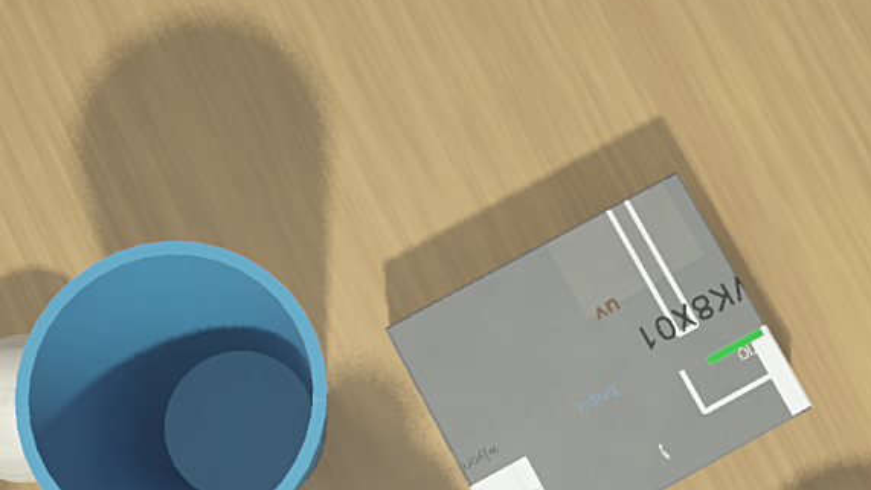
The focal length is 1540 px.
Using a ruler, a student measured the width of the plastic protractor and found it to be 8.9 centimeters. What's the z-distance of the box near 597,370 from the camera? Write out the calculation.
True size ≈ 8.9 cm
Edge pixels: (449, 450), (743, 288)
Size in the image = √((743 − 449)² + (450 − 288)²) = 336 px
Distance = focal length × true size / size in the image = 1540 × 8.9 / 336 = 40.8 cm
